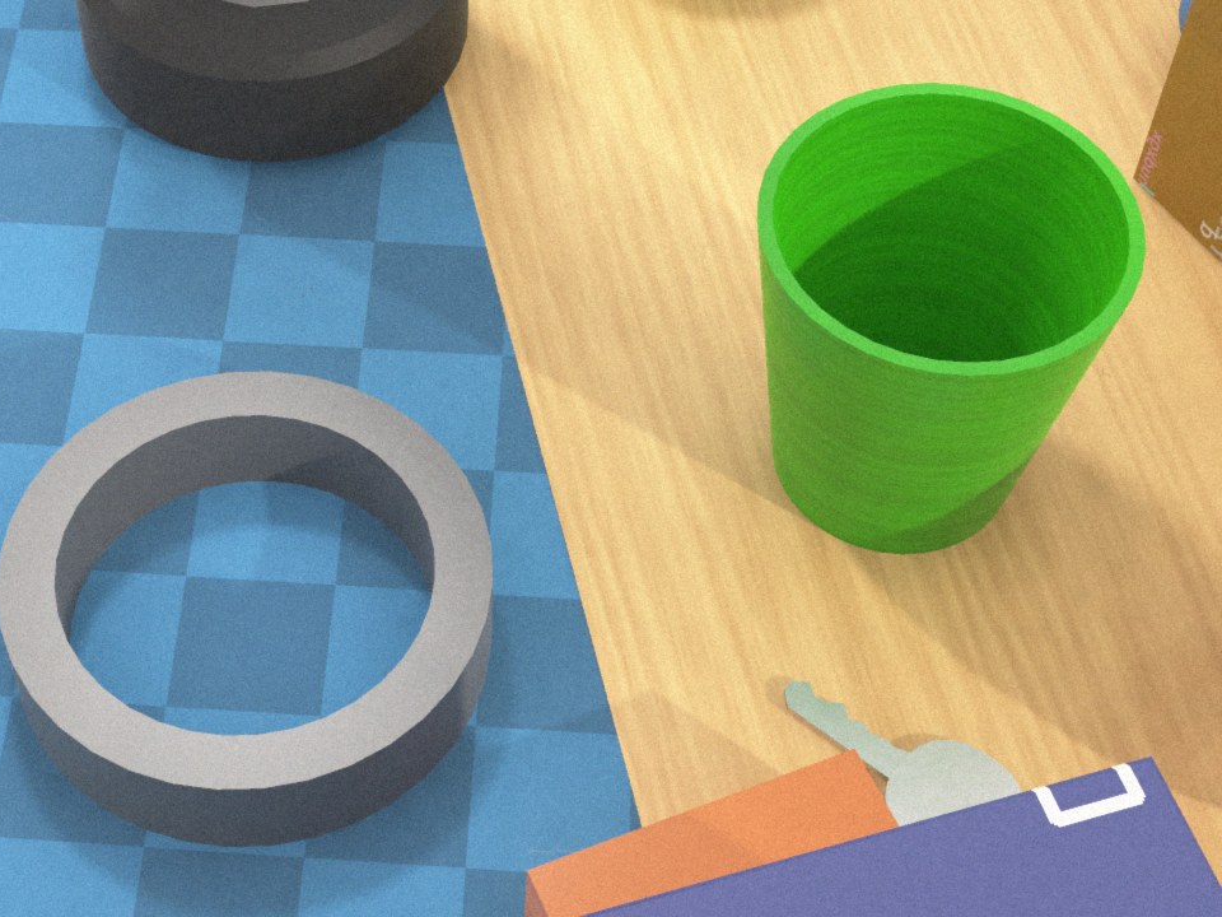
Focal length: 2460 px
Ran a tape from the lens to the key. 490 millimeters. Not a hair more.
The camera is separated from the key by 490 millimeters.
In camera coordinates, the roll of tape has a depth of 527 millimeters.
